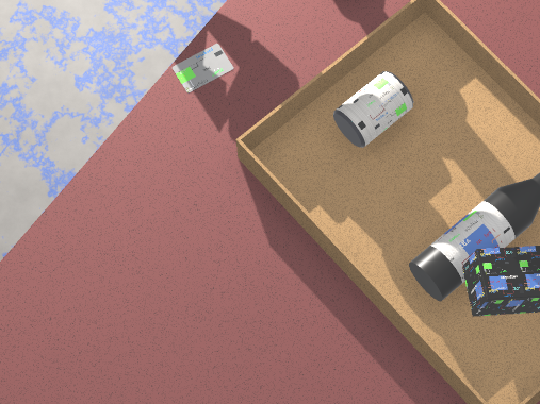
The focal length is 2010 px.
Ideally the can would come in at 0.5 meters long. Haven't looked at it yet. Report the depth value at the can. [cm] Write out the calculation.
Real span ≈ 12.4 cm
Edge pixels: (343, 133), (404, 84)
Apparent span = √((404 - 343)² + (133 - 84)²) = 78 px
Distance = focal length · real span / apparent span = 2010 · 12.4 / 78 = 319.5 cm
